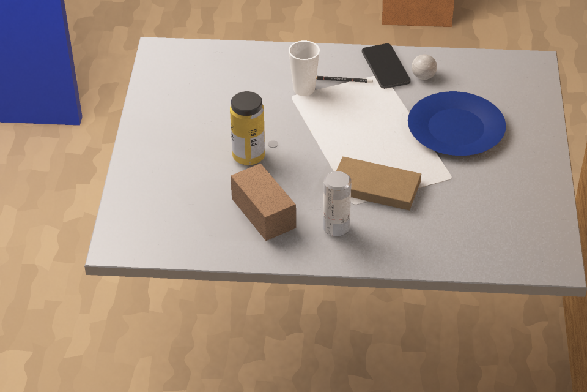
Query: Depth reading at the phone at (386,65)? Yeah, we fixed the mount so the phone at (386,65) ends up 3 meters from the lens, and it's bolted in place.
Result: 3 meters
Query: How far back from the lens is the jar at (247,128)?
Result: 2.7 meters
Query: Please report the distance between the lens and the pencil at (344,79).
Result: 2.97 meters
